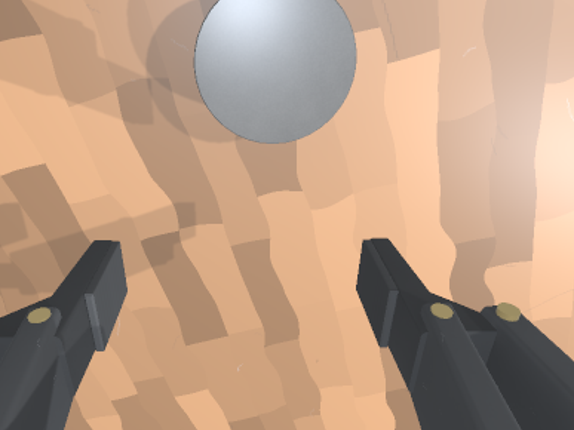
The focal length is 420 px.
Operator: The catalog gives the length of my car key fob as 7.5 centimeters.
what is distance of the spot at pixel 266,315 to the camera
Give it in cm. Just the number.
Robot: 24.5
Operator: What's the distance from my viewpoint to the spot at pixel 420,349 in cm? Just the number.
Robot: 9.7
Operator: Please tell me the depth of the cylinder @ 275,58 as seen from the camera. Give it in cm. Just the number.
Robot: 14.9
